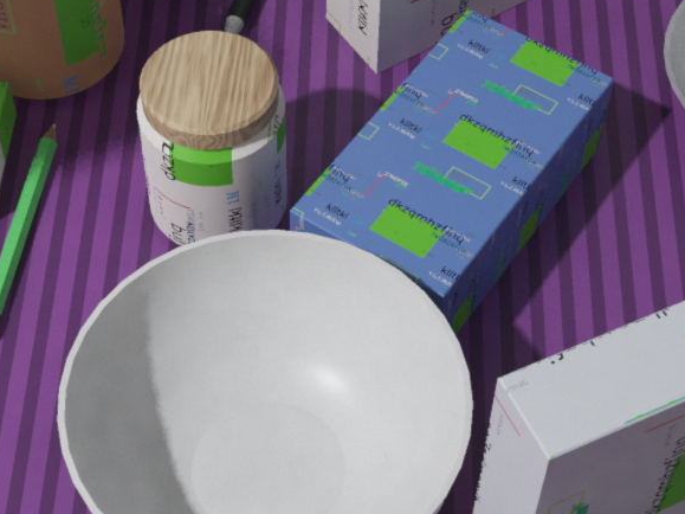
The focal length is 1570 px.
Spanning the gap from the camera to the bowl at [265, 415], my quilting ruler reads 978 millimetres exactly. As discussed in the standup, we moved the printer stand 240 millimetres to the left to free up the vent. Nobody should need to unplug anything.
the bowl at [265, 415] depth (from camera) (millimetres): 978
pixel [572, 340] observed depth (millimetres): 1020
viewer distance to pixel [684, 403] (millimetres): 739
